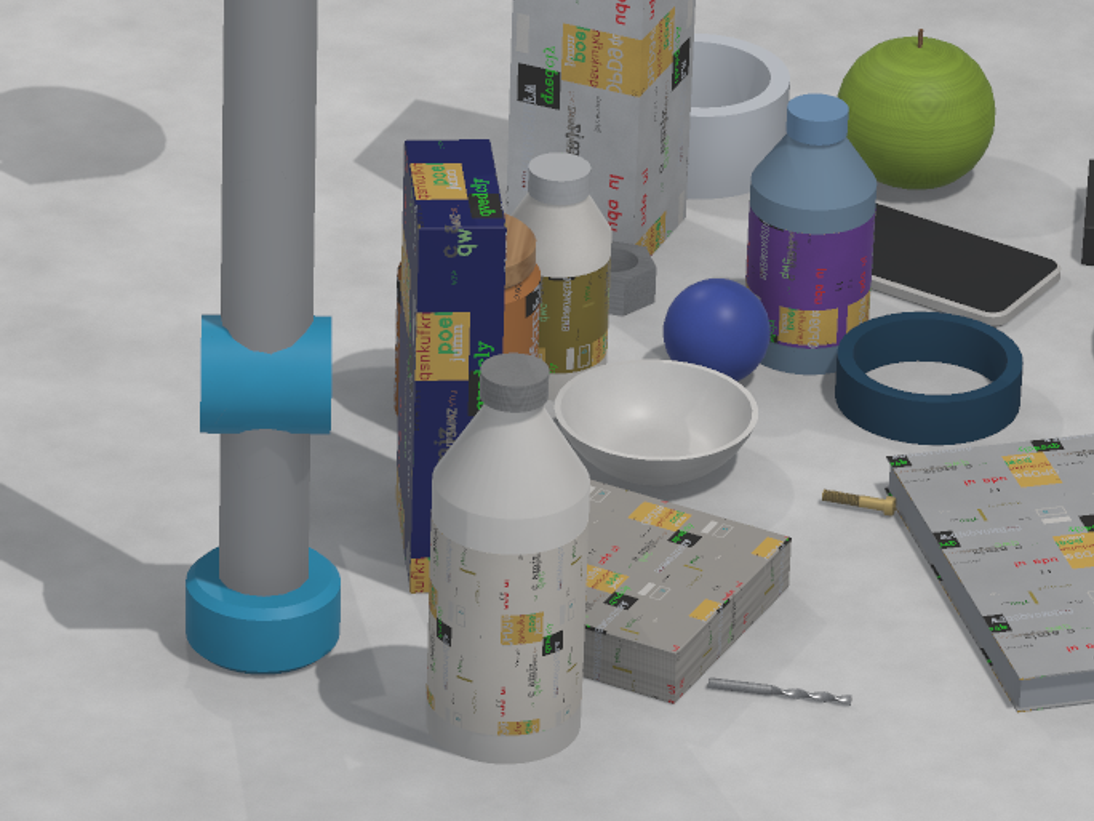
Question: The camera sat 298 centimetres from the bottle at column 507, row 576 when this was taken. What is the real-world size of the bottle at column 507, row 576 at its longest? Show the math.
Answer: Depth = 298.0 cm (as stated)
Edges: (501, 763), (515, 355)
Apparent size = √((515 - 501)² + (763 - 355)²) = 408 px
Focal length ≈ 6760 px
Actual size = depth · apparent size / focal length = 298.0 · 408 / 6760 = 18.0 cm
